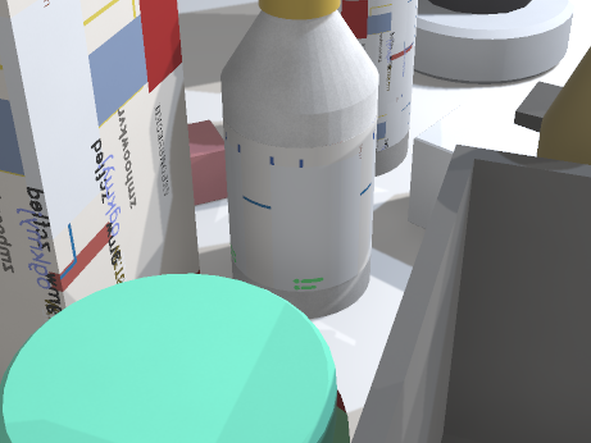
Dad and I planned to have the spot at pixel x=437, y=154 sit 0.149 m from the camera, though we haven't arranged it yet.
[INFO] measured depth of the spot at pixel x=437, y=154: 0.424 m.
